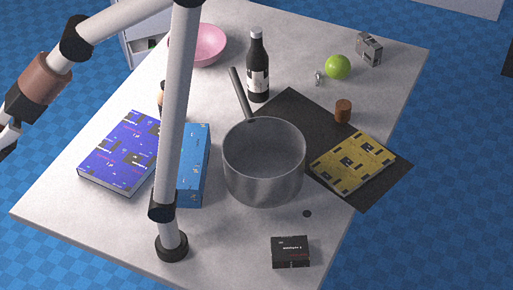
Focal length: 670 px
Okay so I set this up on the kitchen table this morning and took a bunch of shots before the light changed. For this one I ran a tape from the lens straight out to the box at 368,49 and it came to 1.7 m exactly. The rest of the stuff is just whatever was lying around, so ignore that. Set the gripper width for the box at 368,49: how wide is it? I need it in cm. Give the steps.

Distance from the camera = 170.0 cm (from the question)
Endpoints: (356, 38), (380, 60)
Span in pixels = √((380 - 356)² + (60 - 38)²) = 33 px
Physical span = distance from the camera × span in pixels / focal length = 170.0 × 33 / 670 = 8.4 cm
